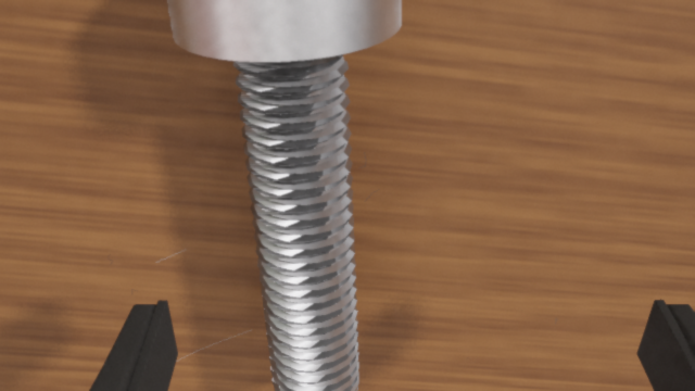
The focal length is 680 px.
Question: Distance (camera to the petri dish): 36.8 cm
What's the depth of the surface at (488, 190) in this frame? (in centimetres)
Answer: 15.4

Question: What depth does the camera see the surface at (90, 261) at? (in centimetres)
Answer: 15.8

